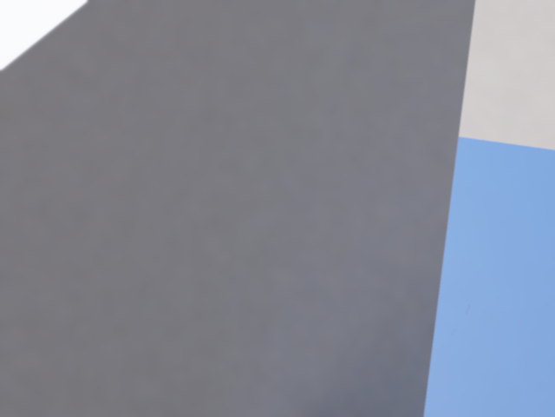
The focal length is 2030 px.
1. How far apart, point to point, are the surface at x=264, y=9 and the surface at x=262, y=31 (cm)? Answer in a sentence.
The Euclidean distance from the surface at x=264, y=9 to the surface at x=262, y=31 measures 0.8cm.
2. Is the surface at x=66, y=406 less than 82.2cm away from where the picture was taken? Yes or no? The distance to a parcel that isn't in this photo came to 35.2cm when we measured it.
Yes
